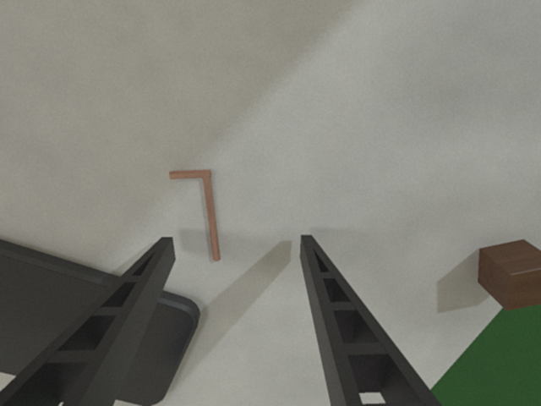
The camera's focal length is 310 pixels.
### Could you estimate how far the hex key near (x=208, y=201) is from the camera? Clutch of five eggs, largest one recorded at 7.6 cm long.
12.6 cm

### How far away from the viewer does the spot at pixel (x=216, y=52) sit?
10.7 cm

